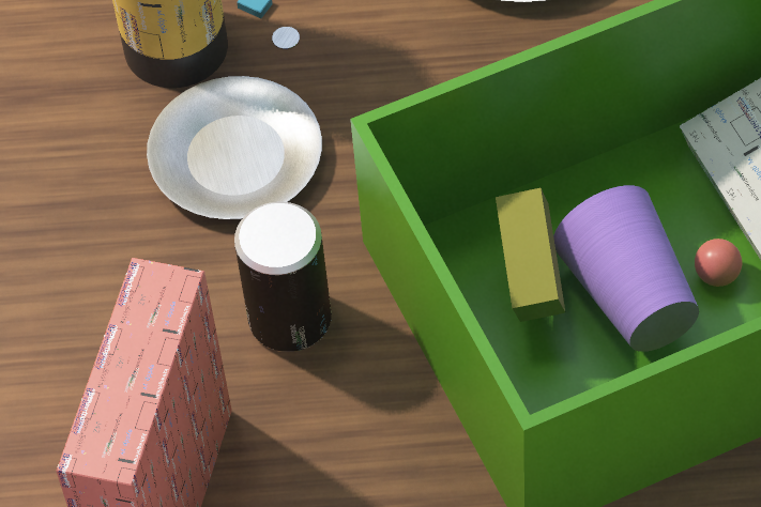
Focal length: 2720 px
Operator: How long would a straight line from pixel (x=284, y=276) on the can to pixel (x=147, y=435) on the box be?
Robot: 0.22 m
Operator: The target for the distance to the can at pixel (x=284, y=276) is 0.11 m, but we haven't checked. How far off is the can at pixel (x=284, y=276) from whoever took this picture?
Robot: 2.05 m
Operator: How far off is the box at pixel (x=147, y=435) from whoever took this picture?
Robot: 1.87 m
